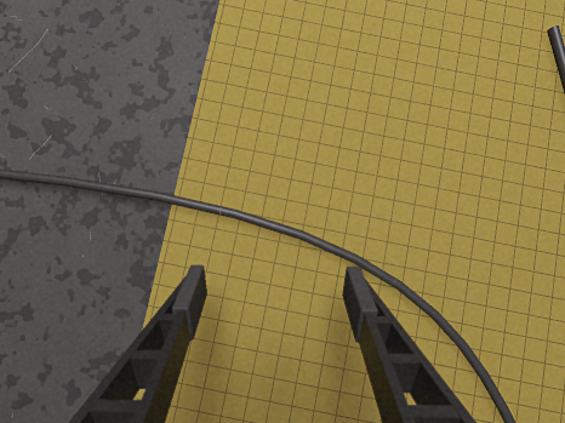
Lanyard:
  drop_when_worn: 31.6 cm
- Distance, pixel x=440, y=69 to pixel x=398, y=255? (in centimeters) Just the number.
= 11
